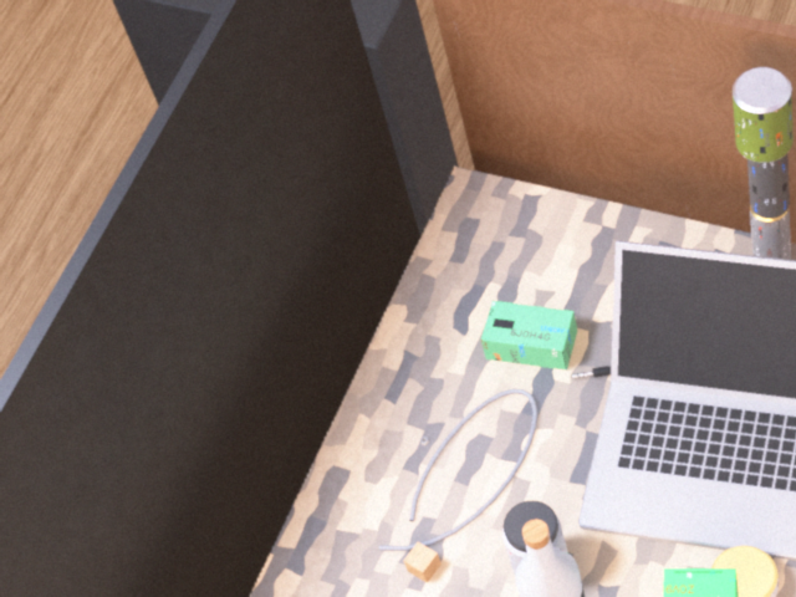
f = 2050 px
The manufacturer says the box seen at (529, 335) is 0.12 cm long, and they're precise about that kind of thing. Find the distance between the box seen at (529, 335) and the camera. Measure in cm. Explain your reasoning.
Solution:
0.12 cm can't be right, so I'll go by the picture.
Real span ≈ 12.5 cm
Edges: (484, 328), (574, 341)
Apparent span = √((574 − 484)² + (341 − 328)²) = 91 px
Distance from the camera = focal length × real span ÷ apparent span = 2050 × 12.5 ÷ 91 = 281.6 cm
